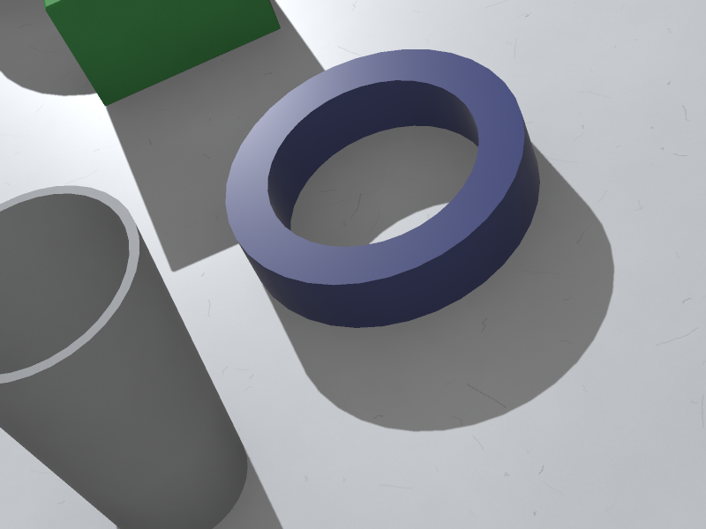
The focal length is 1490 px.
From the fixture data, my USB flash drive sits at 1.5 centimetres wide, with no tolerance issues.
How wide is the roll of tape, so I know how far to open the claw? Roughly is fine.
10 centimetres
